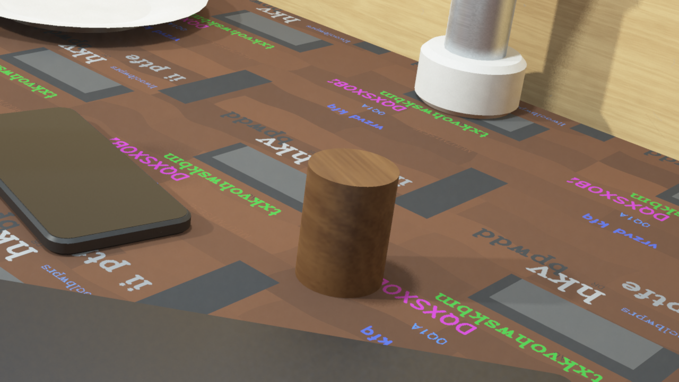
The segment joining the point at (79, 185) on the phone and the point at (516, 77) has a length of 30 centimetres.
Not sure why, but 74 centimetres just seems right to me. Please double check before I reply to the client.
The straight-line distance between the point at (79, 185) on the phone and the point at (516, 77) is 30 centimetres.
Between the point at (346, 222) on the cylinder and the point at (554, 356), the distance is 10 centimetres.
